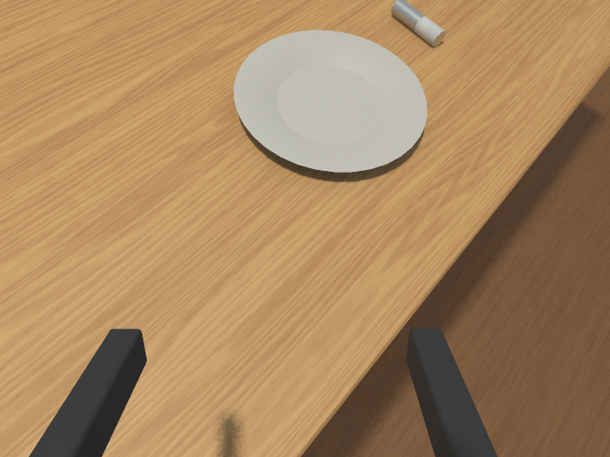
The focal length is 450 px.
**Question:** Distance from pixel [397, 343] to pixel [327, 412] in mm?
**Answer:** 763 mm

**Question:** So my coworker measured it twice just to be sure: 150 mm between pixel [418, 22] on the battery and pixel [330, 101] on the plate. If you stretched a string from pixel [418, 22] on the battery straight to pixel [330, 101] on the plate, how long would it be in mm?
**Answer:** 150 mm

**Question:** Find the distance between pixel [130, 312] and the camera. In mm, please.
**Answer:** 317 mm

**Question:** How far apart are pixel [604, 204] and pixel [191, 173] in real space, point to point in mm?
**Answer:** 1307 mm

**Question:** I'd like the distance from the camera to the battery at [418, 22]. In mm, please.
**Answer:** 488 mm

